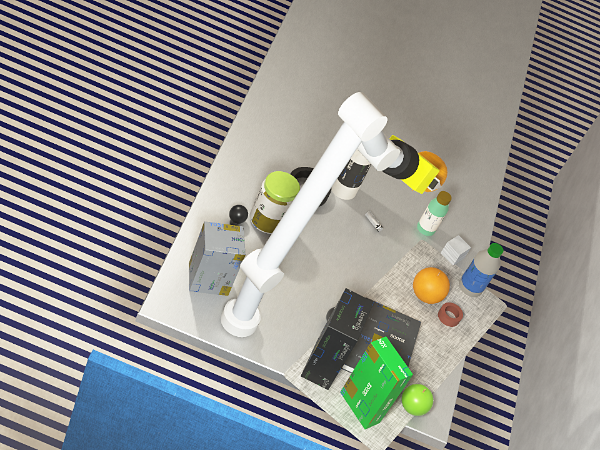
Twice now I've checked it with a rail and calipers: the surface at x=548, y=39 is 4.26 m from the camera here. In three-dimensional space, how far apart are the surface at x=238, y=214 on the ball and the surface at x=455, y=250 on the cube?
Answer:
0.48 m
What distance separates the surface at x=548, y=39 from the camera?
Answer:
4.26 m
